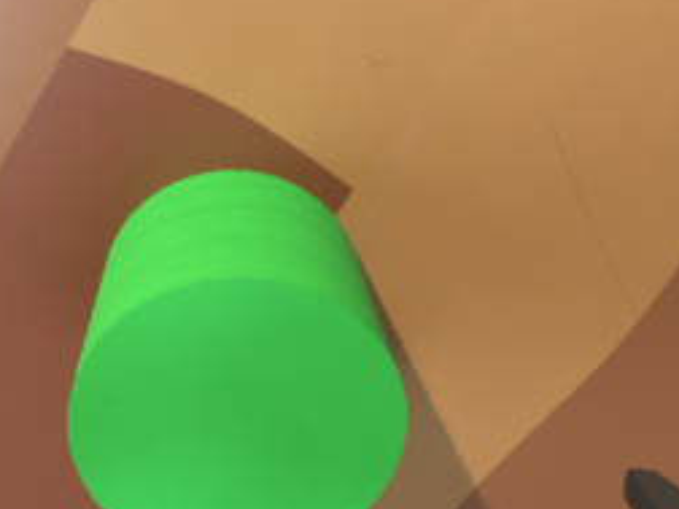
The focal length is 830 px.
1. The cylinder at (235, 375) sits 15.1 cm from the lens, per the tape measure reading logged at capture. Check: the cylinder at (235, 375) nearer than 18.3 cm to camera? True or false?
True
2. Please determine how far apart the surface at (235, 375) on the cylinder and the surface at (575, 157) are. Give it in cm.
9.8
